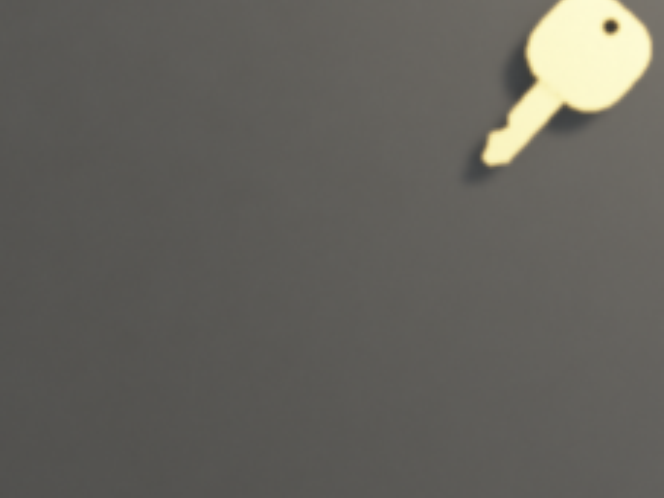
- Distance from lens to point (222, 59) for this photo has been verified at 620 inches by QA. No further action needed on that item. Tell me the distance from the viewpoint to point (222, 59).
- Roughly 10.4 inches. The 620 inches figure must have the wrong number or unit.
